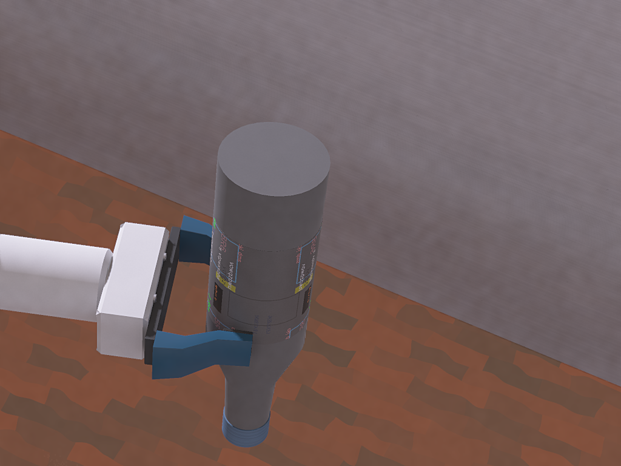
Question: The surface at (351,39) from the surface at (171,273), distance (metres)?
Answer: 0.371 m.

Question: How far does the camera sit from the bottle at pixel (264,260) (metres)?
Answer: 0.749 m.

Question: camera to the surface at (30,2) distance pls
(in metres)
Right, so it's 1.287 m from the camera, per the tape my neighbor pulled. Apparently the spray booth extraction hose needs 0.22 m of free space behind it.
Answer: 1.287 m.

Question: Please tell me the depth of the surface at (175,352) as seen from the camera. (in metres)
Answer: 0.773 m.

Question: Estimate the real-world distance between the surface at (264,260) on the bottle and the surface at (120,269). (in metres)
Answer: 0.101 m.

